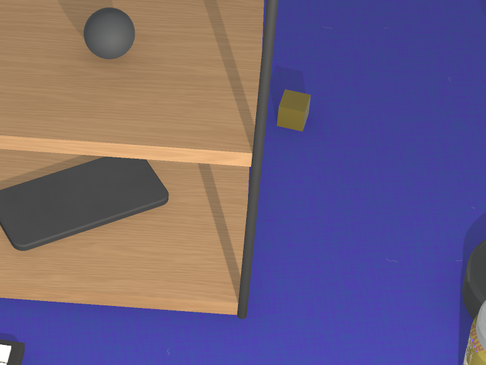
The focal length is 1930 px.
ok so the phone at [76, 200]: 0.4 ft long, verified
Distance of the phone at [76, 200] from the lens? around 4.5 ft
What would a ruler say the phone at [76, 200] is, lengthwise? 0.4 ft
